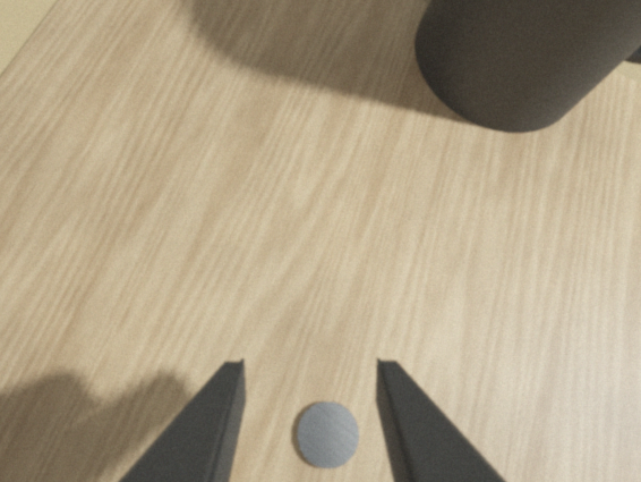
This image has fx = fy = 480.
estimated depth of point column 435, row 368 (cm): 16
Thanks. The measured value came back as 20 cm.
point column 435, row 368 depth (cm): 20
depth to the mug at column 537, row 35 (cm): 19
